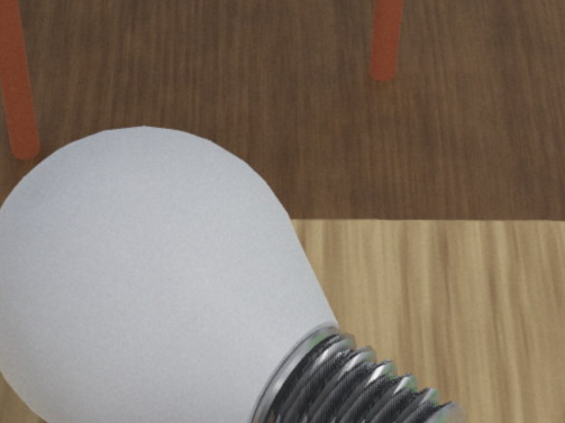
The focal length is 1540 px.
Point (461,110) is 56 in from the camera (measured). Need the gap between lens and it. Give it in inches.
56 in
